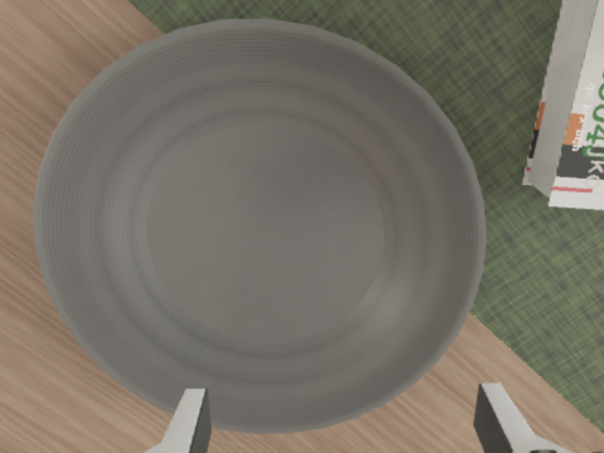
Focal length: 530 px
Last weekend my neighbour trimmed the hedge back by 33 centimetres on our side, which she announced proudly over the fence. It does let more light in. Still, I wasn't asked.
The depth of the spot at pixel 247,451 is 28 centimetres.
